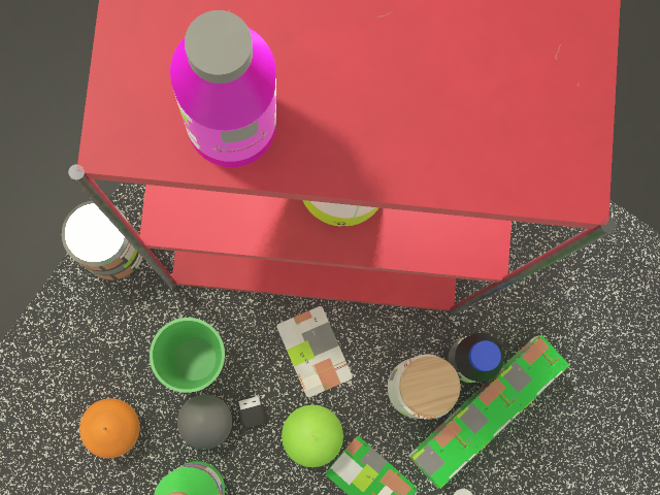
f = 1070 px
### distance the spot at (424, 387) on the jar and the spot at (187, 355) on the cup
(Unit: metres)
0.266 metres

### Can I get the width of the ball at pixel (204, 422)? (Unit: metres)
0.055 metres

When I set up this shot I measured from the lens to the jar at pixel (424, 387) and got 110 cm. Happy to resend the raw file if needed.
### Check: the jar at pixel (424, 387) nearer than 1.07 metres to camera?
No

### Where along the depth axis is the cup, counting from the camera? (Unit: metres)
1.203 metres

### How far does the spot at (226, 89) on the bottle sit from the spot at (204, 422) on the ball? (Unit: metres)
0.679 metres

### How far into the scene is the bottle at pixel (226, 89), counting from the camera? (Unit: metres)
0.518 metres

